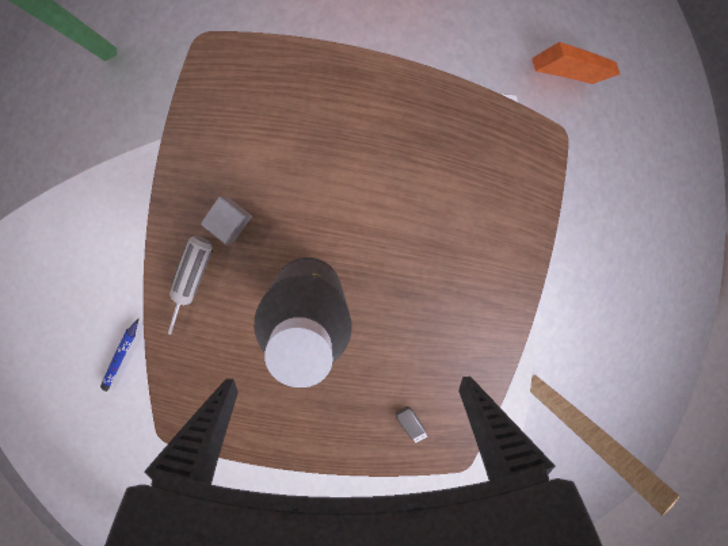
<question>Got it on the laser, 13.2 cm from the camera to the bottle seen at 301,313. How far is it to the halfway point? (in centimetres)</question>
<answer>6.6 cm</answer>
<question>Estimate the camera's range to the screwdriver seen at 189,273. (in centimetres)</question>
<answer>19.3 cm</answer>
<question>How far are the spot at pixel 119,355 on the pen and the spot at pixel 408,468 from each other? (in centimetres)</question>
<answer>31.2 cm</answer>
